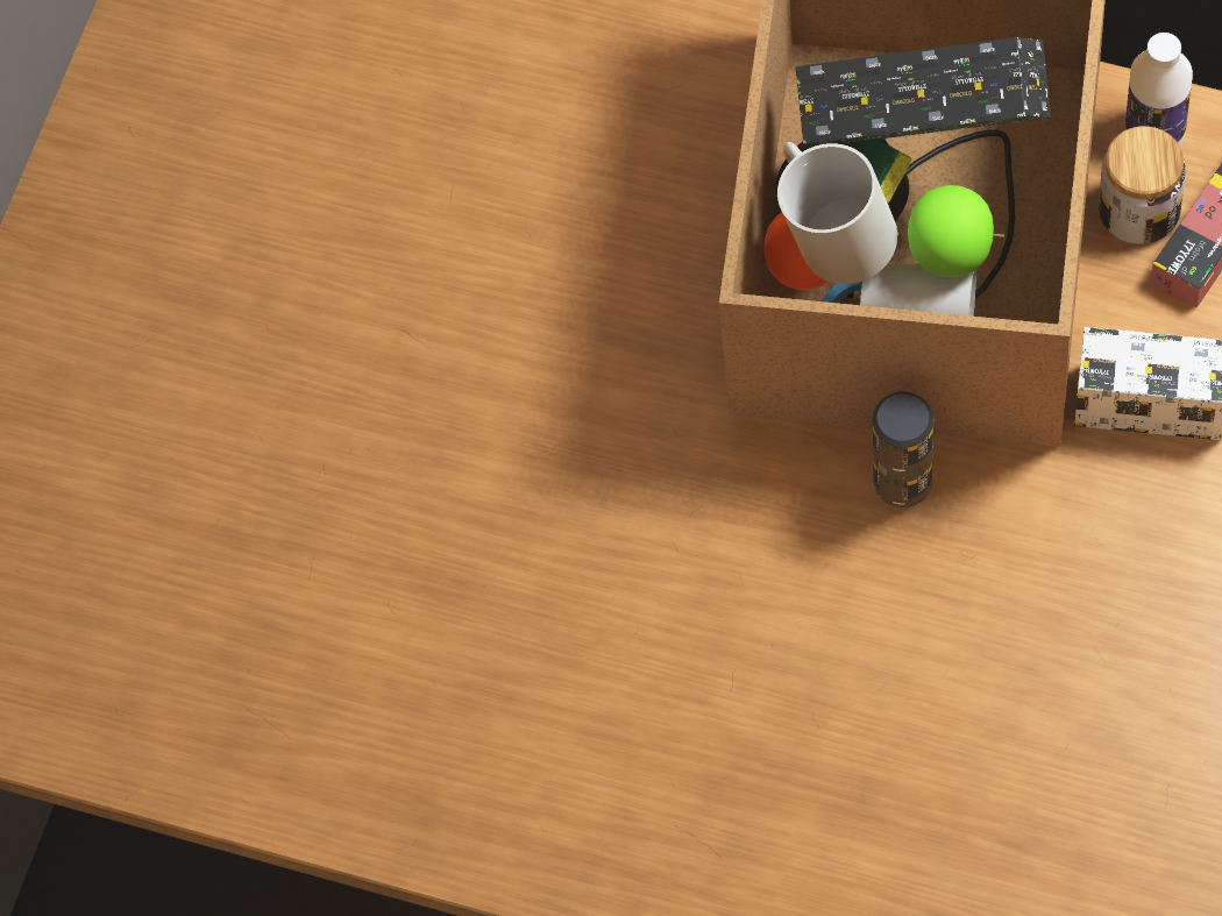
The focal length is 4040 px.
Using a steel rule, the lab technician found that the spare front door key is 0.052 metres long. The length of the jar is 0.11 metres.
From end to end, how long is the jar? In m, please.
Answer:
0.11m
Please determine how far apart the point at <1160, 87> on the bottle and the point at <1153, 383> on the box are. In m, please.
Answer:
0.28m
